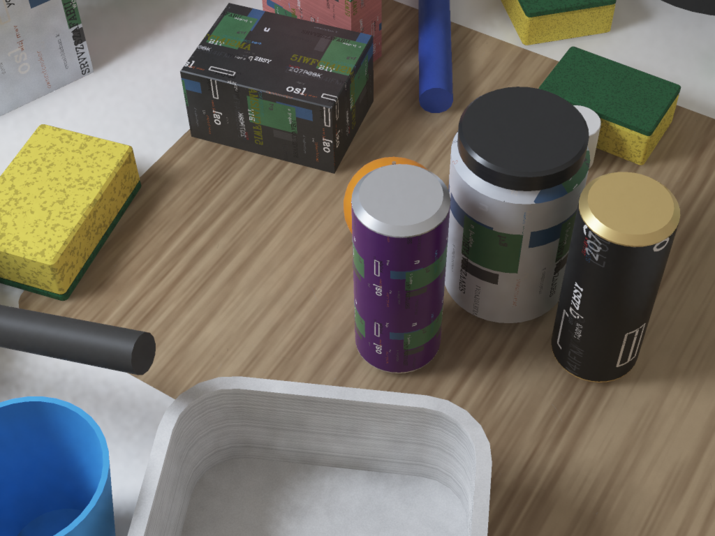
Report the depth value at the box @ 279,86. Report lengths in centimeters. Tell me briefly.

The scene depth at the box @ 279,86 is 76.7 centimetres.

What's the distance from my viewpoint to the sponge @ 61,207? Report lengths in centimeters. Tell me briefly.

The sponge @ 61,207 is at a depth of 73.1 centimetres.

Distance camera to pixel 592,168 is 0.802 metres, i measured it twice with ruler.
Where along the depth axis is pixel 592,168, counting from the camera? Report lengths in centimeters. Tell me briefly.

Pixel 592,168 has a depth from the camera of 80.2 centimetres.

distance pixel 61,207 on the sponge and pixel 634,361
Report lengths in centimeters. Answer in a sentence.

The segment joining pixel 61,207 on the sponge and pixel 634,361 has a length of 37.3 centimetres.

